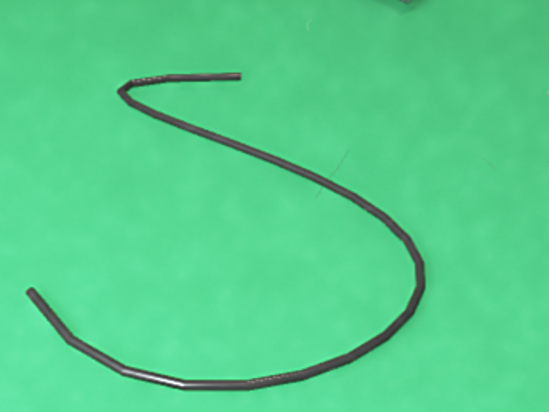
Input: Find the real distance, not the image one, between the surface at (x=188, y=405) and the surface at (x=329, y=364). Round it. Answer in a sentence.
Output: It comes to 0.04 meters.
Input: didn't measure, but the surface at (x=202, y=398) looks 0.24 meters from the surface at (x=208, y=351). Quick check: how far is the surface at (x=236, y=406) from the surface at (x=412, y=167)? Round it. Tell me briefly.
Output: Somewhere around 0.13 meters.
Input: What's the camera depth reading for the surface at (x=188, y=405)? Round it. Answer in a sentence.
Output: It's about 0.29 meters away.
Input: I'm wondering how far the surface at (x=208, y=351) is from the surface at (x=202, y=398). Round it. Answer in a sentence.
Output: It comes to 0.02 meters.
